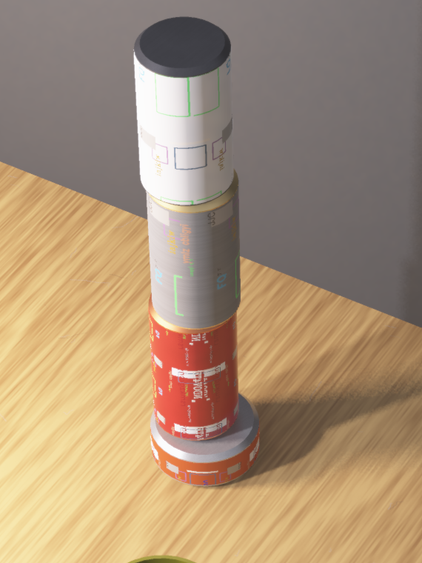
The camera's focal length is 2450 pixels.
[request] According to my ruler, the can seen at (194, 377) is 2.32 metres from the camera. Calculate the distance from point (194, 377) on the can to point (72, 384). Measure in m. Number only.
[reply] 0.23
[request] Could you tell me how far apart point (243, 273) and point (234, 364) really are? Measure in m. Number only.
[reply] 0.3
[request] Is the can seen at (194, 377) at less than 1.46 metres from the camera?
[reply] nope
